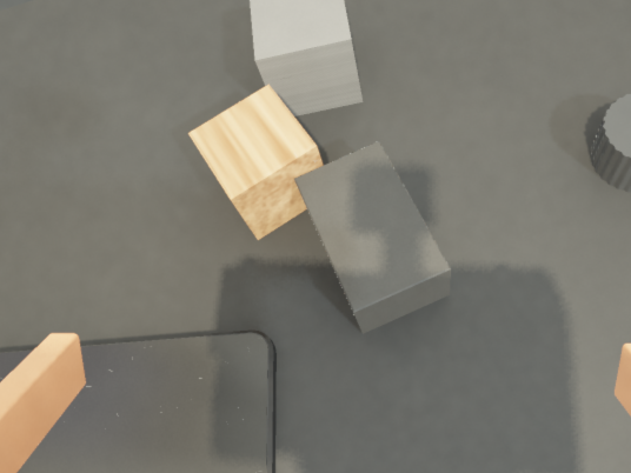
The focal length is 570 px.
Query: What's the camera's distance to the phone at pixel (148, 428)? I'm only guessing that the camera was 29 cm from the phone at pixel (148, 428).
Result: Roughly 23.5 cm.
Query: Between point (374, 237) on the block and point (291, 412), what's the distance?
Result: About 8 cm, straight-line.
